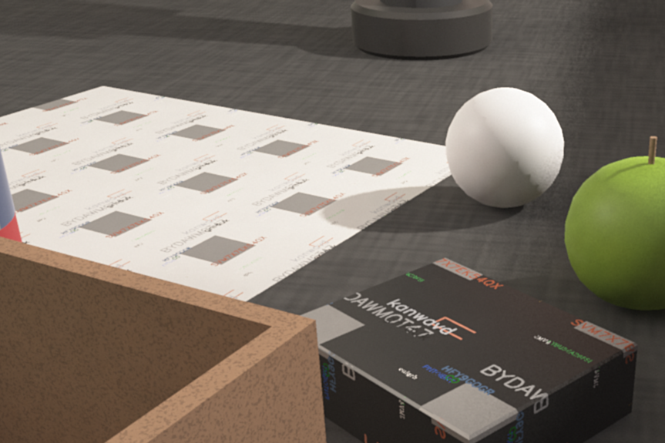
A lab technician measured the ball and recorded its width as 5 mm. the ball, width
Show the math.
5 mm can't be right, so I'll go by the picture.
Distance ≈ 45.6 cm
Endpoints: (454, 117), (554, 177)
Apparent size = sqrt((554 - 454)^2 + (177 - 117)^2) = 117 px
Focal length ≈ 980 px
Actual size = distance * apparent size / focal length = 45.6 * 117 / 980 = 5.4 cm
